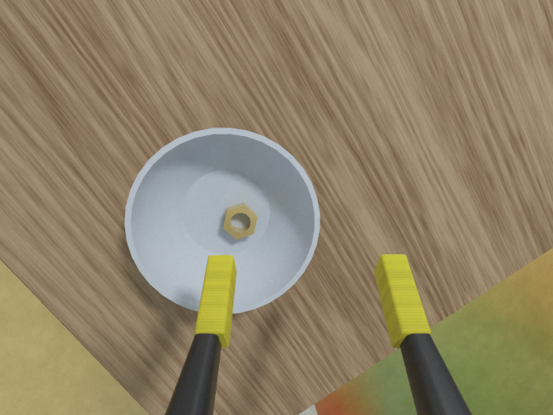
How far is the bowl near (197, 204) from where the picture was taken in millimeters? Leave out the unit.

202

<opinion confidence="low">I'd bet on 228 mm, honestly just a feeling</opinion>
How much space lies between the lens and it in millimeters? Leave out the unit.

202

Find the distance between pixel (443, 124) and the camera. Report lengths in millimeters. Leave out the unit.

219

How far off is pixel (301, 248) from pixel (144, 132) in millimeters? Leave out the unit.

117

